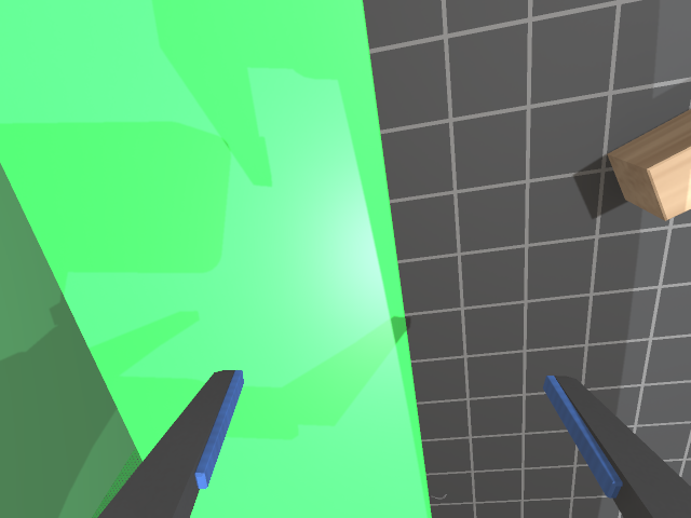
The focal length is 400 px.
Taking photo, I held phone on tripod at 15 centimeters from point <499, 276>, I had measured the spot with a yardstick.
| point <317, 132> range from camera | 13.2 centimeters. |
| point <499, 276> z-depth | 15 centimeters. |
